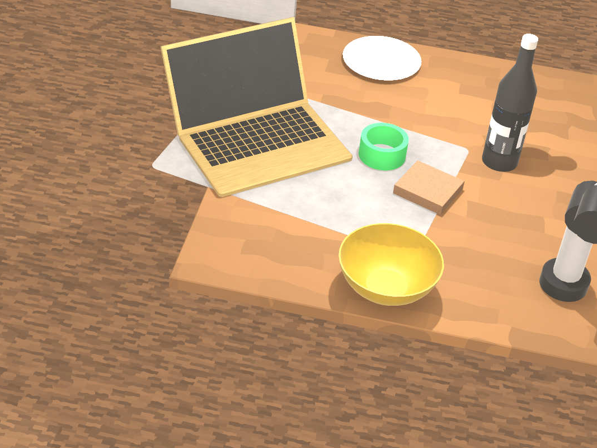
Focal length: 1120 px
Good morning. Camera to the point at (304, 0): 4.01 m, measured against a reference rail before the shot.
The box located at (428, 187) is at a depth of 2.23 m.
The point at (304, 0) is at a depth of 4.01 m.
